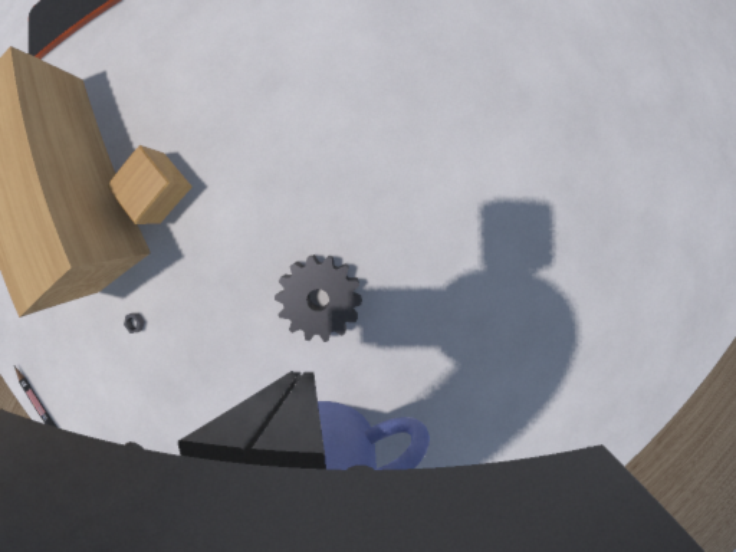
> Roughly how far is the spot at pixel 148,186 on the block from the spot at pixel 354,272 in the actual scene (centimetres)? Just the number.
13.1
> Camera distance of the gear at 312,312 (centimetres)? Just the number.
21.3
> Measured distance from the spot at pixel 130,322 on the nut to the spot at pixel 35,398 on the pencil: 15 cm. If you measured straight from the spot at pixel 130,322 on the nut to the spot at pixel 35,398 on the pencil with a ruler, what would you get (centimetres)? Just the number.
15
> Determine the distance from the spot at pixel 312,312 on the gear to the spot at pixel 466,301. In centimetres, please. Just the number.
9.4
